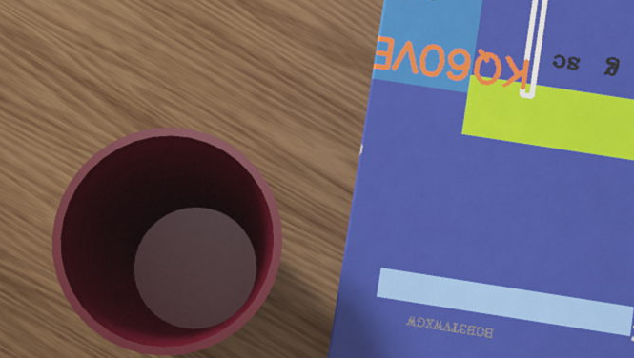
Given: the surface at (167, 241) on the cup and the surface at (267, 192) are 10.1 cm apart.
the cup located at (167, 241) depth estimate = 58.3 cm
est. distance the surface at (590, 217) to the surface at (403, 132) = 7.7 cm
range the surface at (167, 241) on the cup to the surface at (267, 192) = 10.1 cm
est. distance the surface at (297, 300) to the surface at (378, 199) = 7.1 cm
